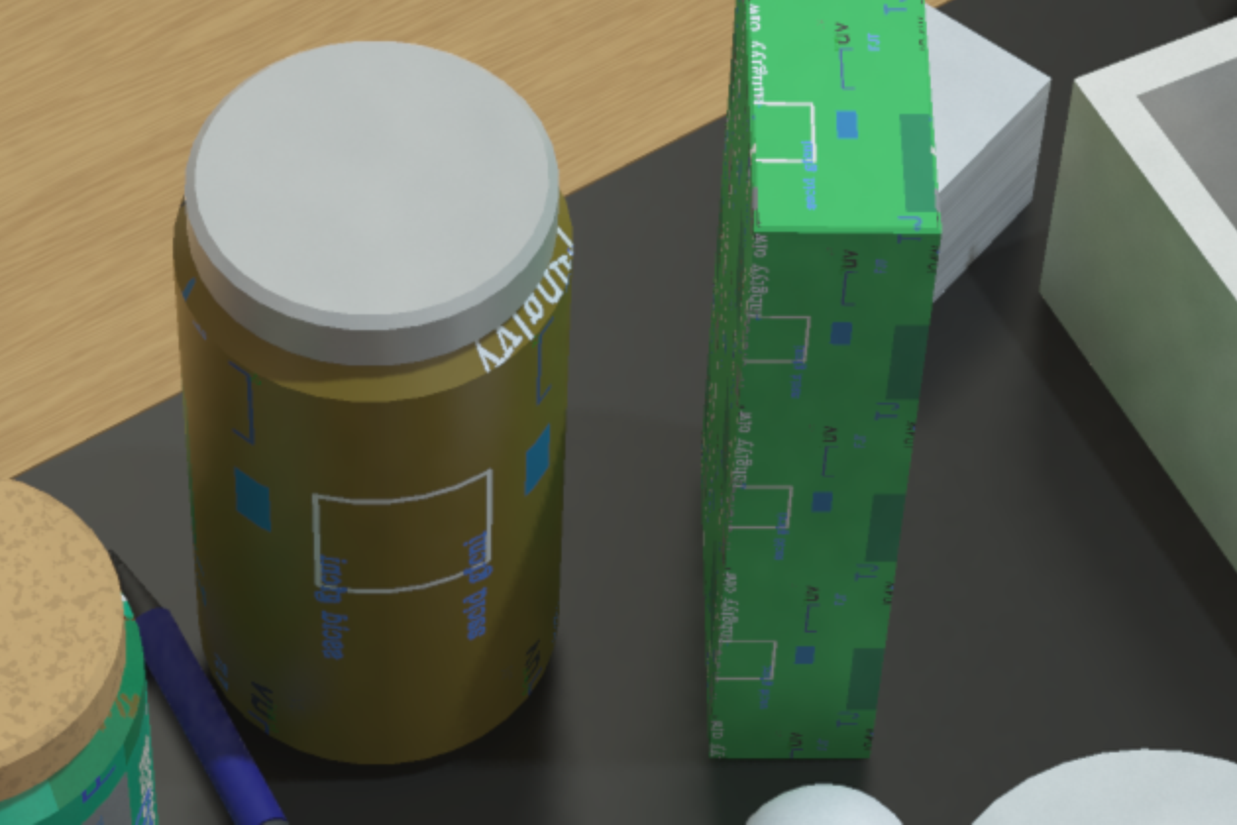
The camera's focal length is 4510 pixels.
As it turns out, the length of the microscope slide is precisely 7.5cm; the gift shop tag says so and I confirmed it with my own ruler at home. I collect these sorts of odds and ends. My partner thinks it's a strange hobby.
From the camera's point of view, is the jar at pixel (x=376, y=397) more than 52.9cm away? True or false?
true
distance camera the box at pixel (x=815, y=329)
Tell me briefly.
Close to 83.8cm.
